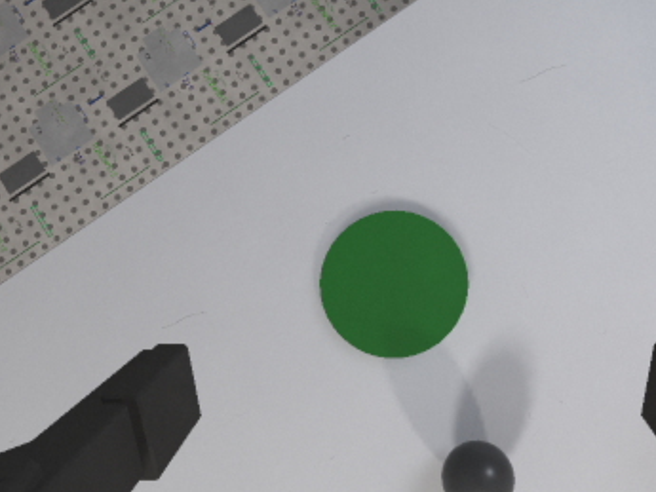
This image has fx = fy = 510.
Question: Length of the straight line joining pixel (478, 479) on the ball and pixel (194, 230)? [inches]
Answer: 8.8 in

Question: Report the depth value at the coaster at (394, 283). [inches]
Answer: 11.8 in

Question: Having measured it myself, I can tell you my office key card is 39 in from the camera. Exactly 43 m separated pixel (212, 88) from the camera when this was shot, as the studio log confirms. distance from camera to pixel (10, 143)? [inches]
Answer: 45.6 in

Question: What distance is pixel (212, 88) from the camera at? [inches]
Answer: About 43.2 in, going by the photo. Is 43 m a typo?

